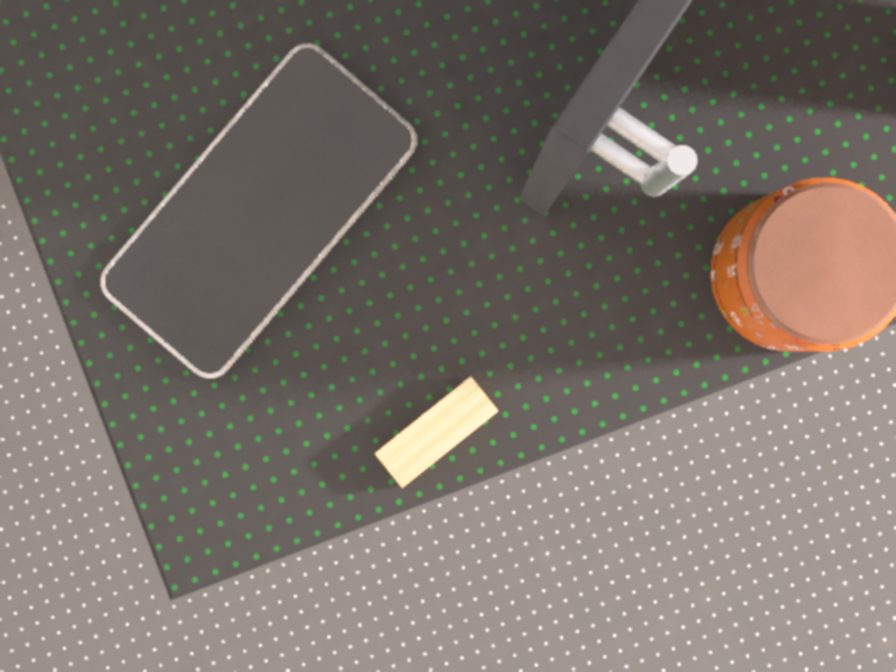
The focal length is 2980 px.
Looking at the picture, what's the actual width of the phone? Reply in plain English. The phone measures 7 centimetres across.
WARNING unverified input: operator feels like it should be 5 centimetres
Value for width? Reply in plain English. Width-wise, the phone comes in at 7 centimetres.
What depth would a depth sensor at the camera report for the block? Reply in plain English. The depth of the block is 136 centimetres.
